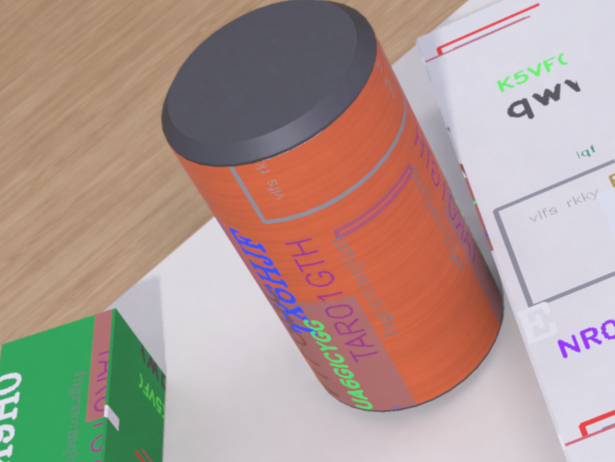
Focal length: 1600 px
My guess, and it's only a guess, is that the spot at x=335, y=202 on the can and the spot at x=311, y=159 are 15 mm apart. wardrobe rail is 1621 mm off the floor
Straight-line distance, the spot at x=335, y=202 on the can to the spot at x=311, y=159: 17 mm.
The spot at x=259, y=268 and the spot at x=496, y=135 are 103 mm apart.
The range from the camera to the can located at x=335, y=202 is 442 mm.
